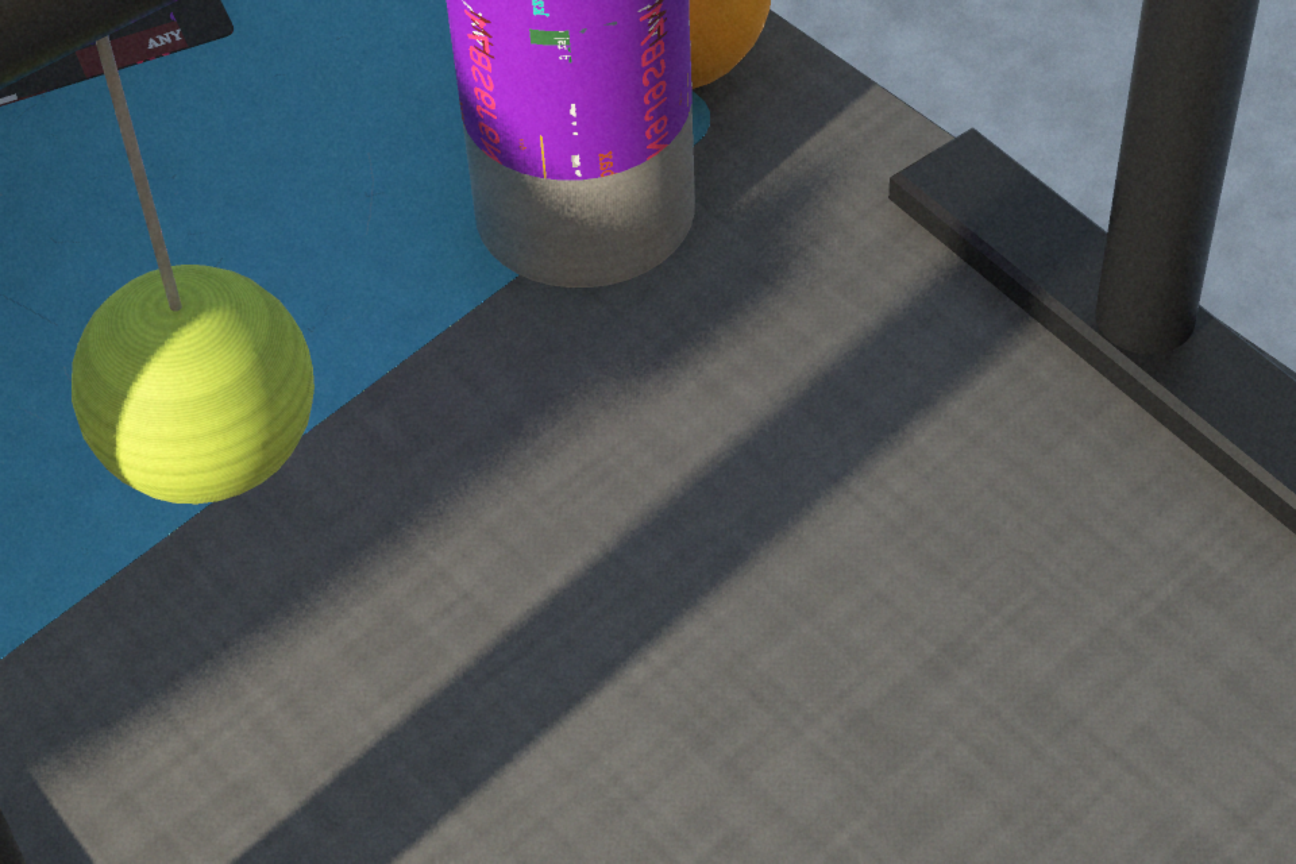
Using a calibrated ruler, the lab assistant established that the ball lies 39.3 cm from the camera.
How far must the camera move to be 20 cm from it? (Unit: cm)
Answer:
19.3 cm
